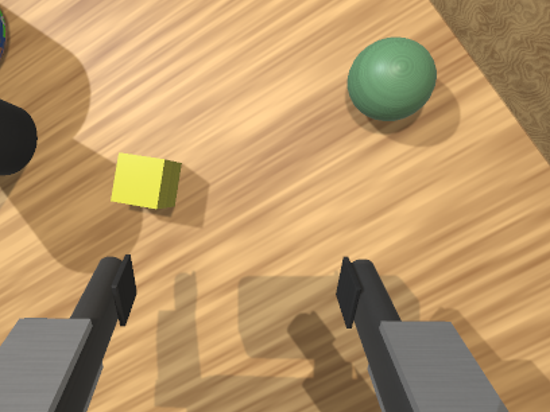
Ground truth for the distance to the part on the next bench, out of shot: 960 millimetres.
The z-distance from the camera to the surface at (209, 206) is 211 millimetres.
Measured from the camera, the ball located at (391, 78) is 159 millimetres away.
